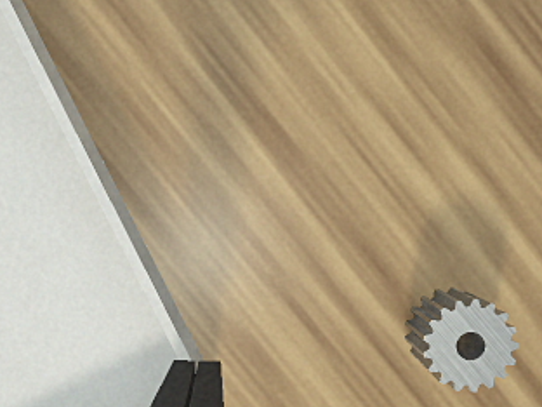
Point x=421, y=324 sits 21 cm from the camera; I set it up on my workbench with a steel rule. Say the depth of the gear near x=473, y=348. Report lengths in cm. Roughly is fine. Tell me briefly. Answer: The depth of the gear near x=473, y=348 is 21 cm.
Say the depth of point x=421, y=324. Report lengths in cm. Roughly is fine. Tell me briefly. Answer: Relative to the camera, point x=421, y=324 sits at a depth of 21 cm.
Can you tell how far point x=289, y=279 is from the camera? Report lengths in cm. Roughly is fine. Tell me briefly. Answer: The z-distance from the camera to point x=289, y=279 is 22 cm.
